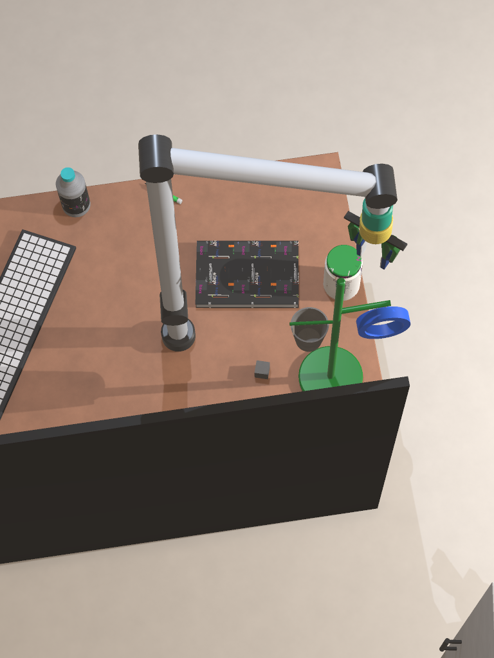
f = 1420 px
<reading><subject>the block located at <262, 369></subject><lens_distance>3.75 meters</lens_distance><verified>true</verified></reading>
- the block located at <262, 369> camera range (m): 3.75
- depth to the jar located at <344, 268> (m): 3.72
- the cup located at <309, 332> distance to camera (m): 3.56
